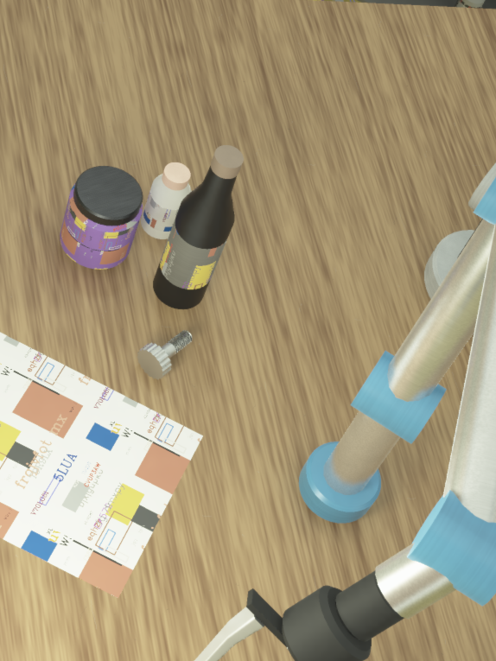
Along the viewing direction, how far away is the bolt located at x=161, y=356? around 1.47 metres
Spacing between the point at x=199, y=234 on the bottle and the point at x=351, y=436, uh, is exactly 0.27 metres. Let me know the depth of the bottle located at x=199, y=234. around 1.46 metres
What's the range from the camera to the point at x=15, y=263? around 1.54 metres
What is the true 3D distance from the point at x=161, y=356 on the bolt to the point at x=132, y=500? around 0.16 metres
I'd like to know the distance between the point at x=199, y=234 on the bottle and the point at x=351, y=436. 0.27 metres
